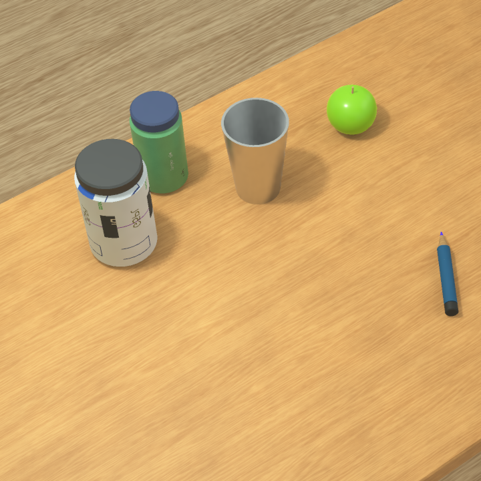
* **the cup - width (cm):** 7
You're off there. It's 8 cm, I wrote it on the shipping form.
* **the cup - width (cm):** 8
